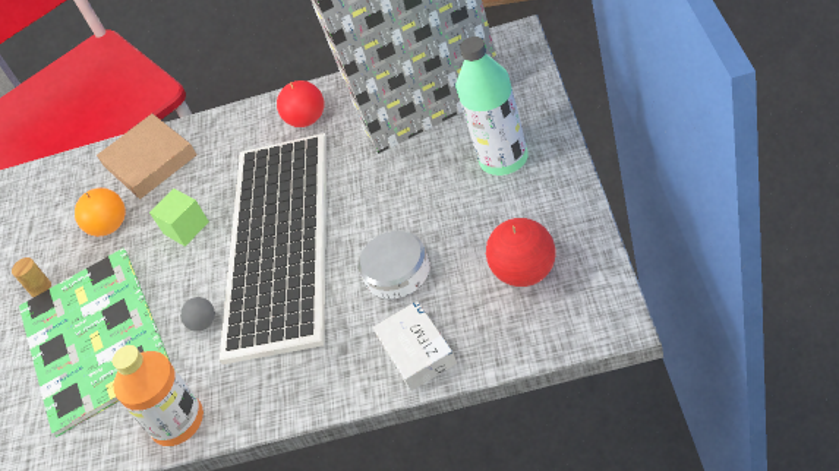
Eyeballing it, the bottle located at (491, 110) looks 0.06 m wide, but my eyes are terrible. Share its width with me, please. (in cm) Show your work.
Distance ~ 126.0 cm
Edges: (464, 112), (512, 99)
Apparent span = sqrt((512 - 464)**2 + (112 - 99)**2) = 50 px
Focal length ~ 1020 px
Real span = distance * apparent span / focal length = 126.0 * 50 / 1020 = 6.2 cm
